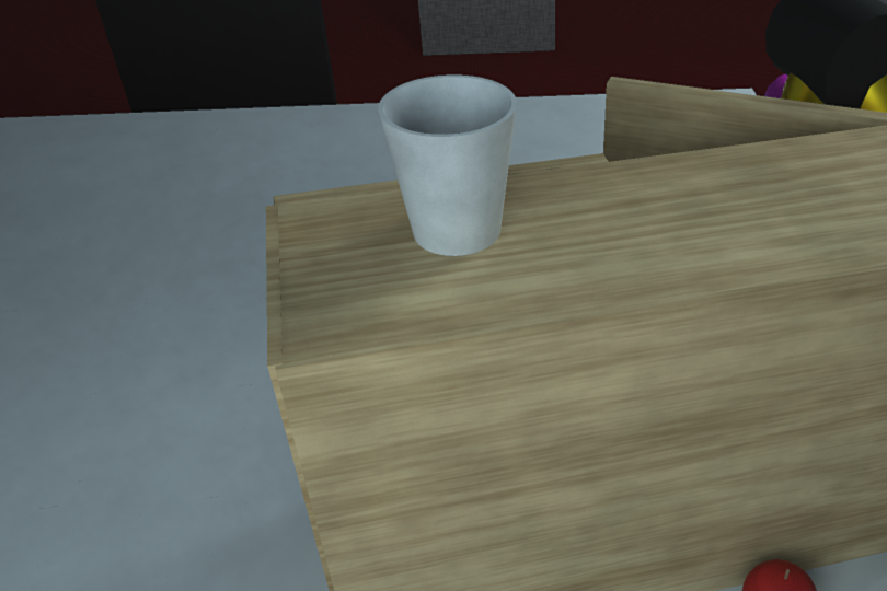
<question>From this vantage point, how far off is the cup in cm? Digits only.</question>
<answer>50.6</answer>
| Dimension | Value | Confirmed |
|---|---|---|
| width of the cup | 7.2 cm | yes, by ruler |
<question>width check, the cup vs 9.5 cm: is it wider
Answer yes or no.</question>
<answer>No</answer>
